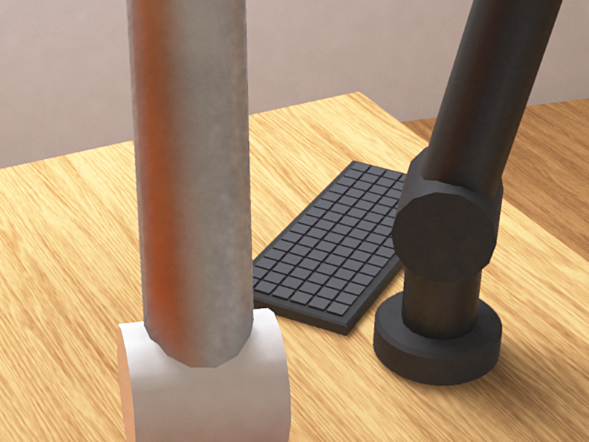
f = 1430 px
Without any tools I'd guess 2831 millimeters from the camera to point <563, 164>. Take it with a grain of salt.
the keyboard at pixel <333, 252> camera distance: 1424 millimeters
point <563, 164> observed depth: 3323 millimeters
